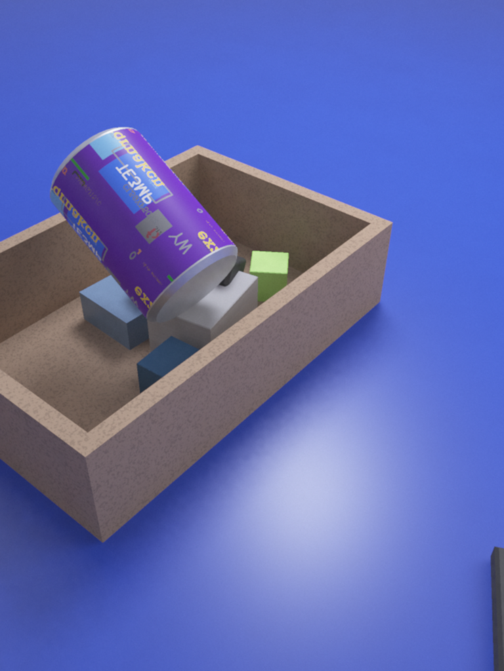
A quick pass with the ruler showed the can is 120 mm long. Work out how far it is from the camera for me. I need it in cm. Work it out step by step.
Actual size = 12.0 cm (given)
Opposite edges: (76, 147), (203, 297)
Size in the image = sqrt((203 - 76)^2 + (297 - 147)^2) = 197 px
Focal length ≈ 730 px
Distance from the camera = focal length * actual size / size in the image = 730 * 12.0 / 197 = 44.5 cm
